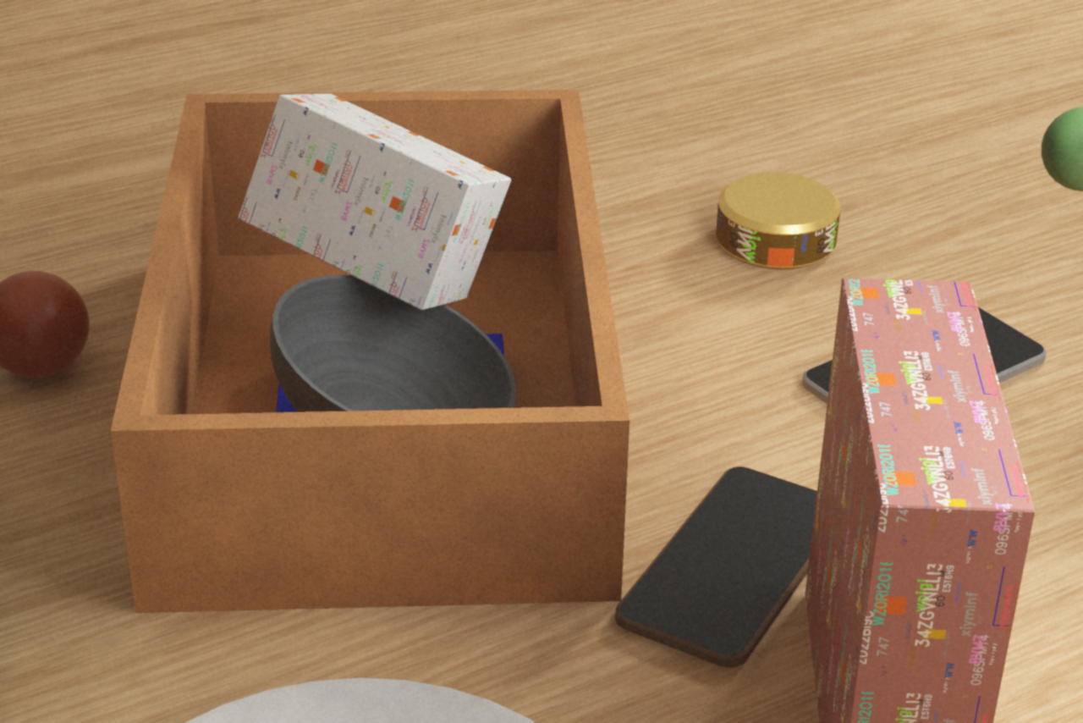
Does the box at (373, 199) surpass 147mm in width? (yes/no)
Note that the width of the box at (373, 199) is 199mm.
Yes.

